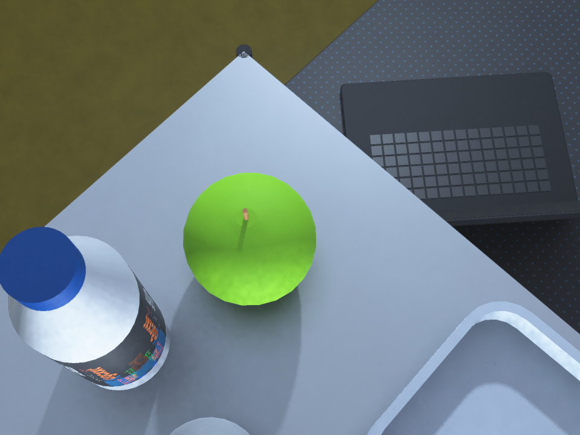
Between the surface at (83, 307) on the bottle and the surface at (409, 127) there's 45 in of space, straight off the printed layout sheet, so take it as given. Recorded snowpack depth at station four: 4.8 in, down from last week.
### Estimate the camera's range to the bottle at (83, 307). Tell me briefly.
Depth: 14.6 in.

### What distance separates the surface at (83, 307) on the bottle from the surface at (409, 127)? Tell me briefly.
45 in

